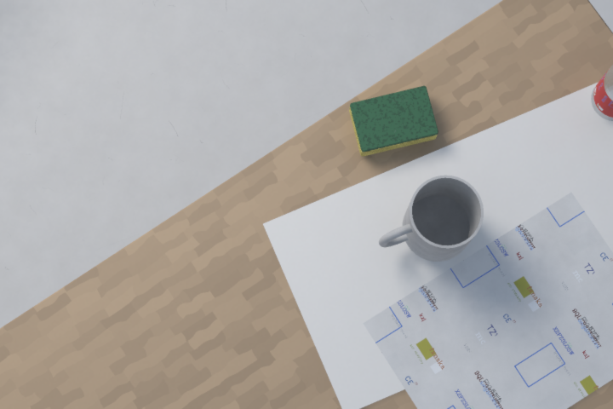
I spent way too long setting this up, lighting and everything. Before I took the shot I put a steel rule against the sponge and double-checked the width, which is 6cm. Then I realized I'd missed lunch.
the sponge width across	6cm.
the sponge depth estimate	149cm.
